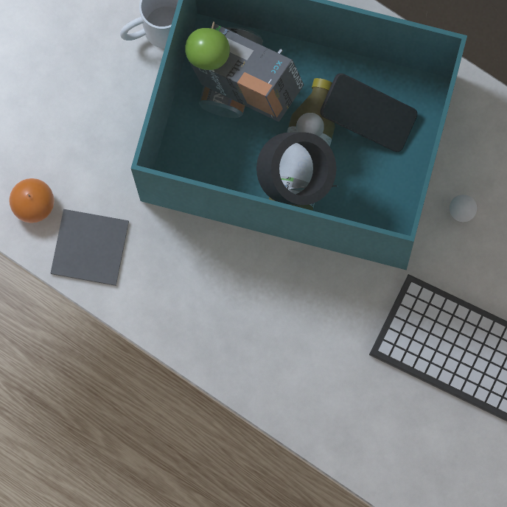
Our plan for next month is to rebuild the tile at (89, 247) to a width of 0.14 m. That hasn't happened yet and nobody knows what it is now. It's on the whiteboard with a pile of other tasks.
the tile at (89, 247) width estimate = 0.1 m
